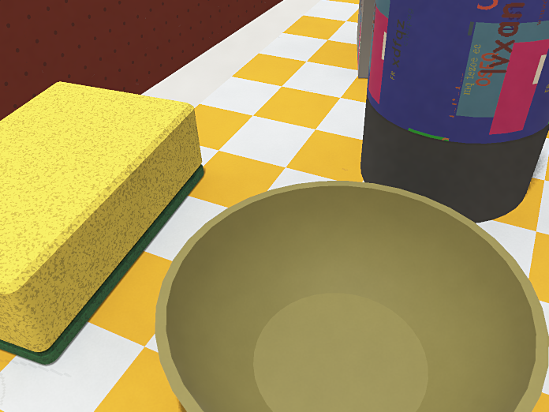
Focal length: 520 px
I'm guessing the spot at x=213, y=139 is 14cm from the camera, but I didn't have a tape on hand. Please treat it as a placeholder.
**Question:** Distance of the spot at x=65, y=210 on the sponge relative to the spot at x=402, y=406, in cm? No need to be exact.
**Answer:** 12cm

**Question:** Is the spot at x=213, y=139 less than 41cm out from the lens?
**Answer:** Yes

